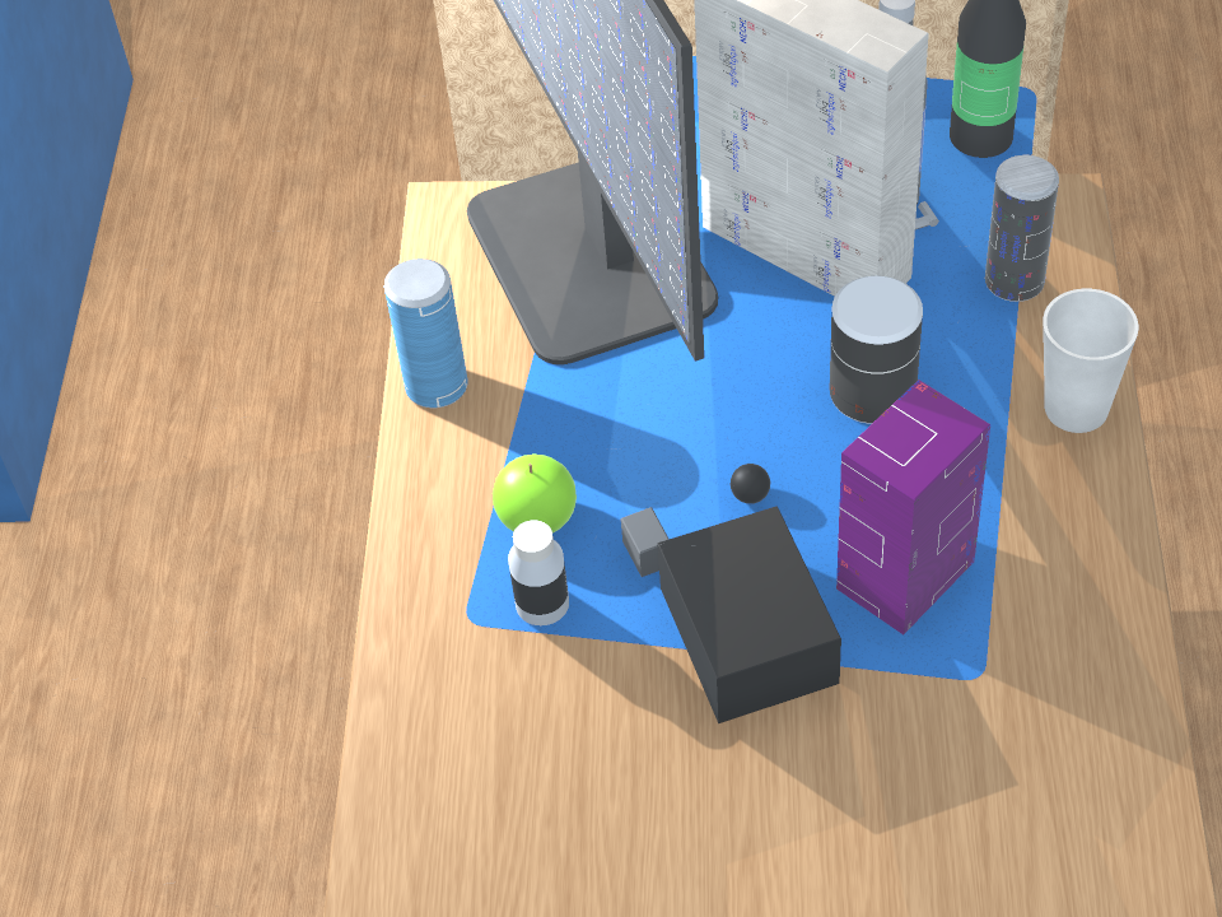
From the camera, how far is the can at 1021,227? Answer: 1.86 m
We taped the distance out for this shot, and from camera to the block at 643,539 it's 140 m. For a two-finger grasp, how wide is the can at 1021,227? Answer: 0.05 m
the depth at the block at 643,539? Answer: Roughly 1.73 m. The 140 m figure must have the wrong number or unit.
